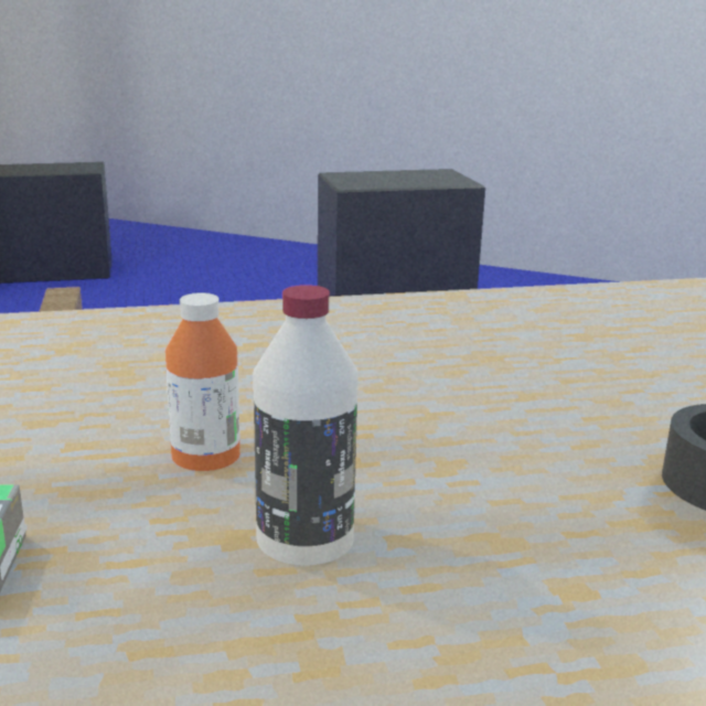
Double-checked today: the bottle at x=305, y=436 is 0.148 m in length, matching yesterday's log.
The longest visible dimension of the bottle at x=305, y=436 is 0.148 m.
